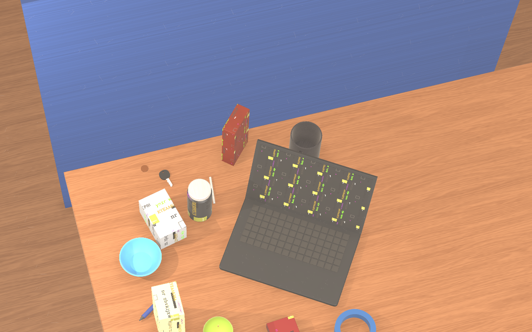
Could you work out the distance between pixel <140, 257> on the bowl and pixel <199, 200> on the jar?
0.22 m
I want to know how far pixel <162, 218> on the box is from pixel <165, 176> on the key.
0.17 m
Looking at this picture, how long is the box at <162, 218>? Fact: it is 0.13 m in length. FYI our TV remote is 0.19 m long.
0.13 m
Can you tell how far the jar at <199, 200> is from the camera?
3.24 m
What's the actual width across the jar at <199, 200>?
0.06 m
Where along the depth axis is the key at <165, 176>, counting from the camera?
3.4 m
